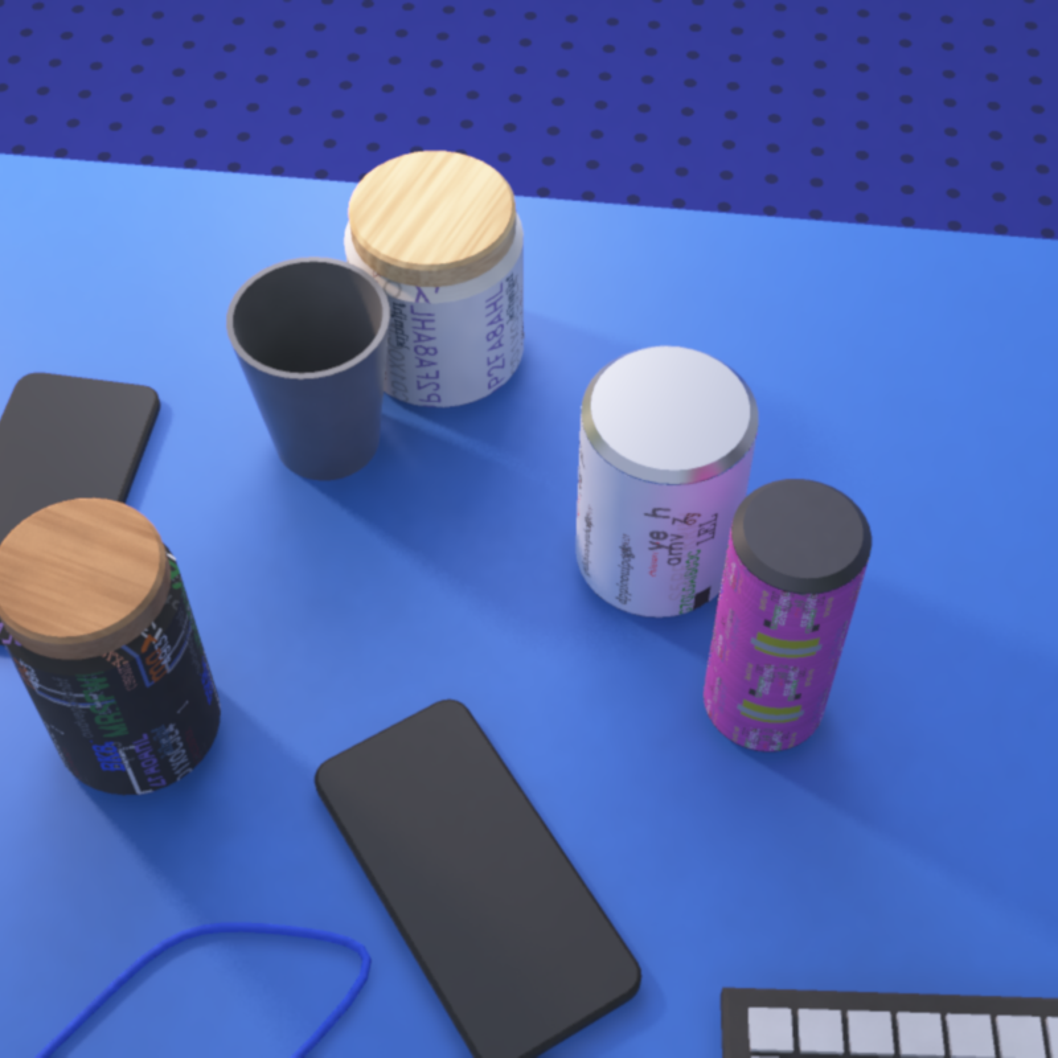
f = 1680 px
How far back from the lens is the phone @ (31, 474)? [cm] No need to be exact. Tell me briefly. About 81 centimeters from the camera.
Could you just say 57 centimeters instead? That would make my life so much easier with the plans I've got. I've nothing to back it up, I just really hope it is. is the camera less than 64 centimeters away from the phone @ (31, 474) Nope.
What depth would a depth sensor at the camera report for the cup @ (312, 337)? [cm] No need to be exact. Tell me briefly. That's 81 centimeters.
